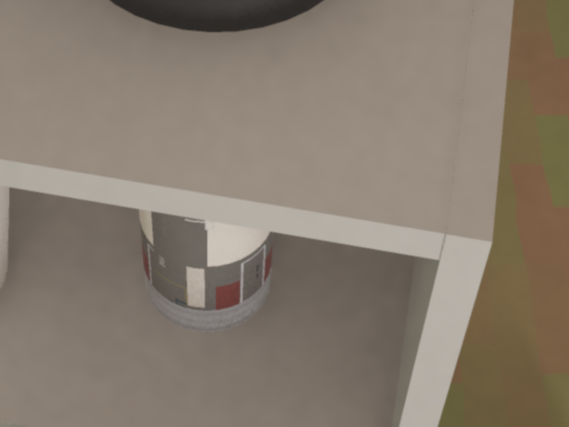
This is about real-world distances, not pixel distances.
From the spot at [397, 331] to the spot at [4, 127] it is 200 mm.
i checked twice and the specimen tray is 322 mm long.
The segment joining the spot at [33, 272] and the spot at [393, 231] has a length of 211 mm.
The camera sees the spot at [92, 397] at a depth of 452 mm.
